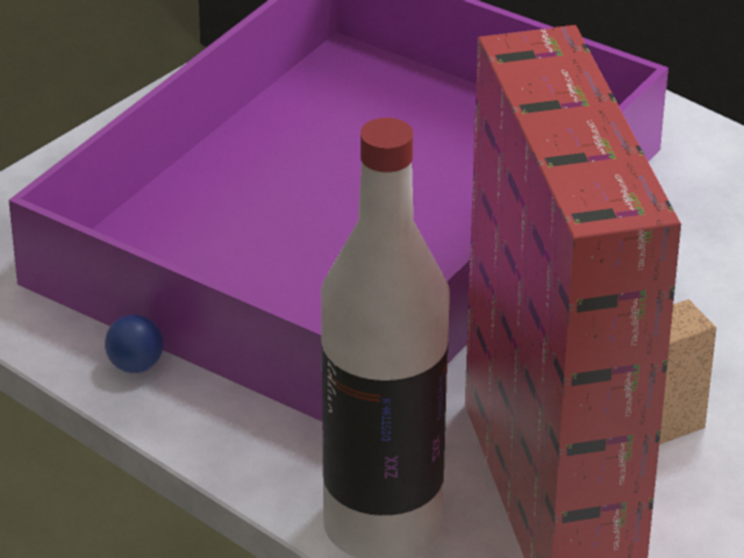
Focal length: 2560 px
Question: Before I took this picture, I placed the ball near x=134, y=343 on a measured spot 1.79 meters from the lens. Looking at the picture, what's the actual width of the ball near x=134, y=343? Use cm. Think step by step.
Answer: Depth = 179.0 cm (from the question)
Opposite edges: (113, 364), (154, 323)
Size in pixels = sqrt((154 - 113)^2 + (364 - 323)^2) = 58 px
Real size = depth * size in pixels / focal length = 179.0 * 58 / 2560 = 4.1 cm
